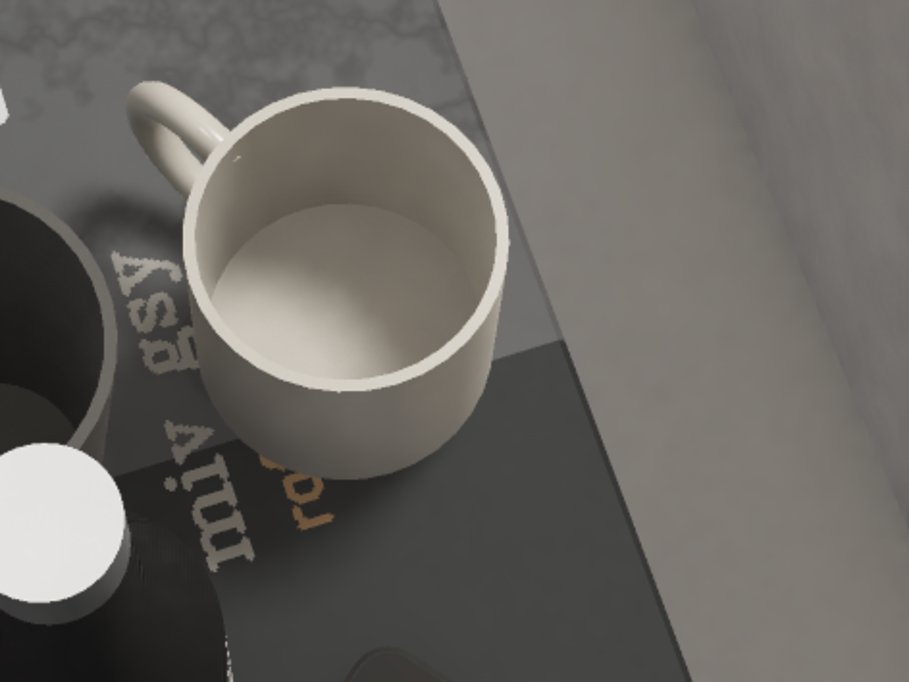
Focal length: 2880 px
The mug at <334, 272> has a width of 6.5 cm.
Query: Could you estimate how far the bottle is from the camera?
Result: ~41.6 cm
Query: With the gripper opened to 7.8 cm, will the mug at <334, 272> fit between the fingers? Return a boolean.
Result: true
